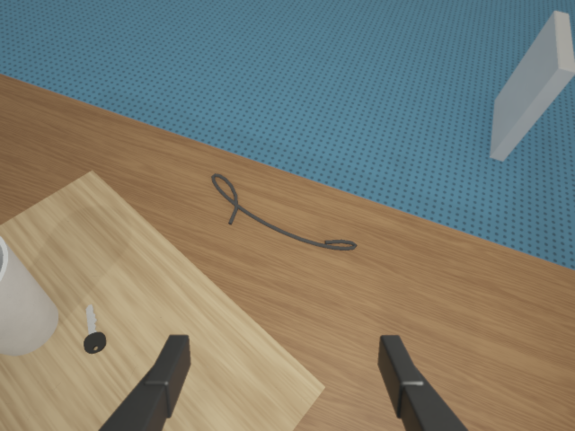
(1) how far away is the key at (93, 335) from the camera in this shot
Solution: 34 cm
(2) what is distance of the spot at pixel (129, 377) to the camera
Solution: 33 cm
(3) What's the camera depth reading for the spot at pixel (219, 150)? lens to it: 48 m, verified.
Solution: I think there's been a mix-up: it looks like 48 cm, not 48 m.
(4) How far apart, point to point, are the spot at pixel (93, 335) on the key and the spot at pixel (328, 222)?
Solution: 27 cm
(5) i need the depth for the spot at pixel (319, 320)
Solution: 37 cm
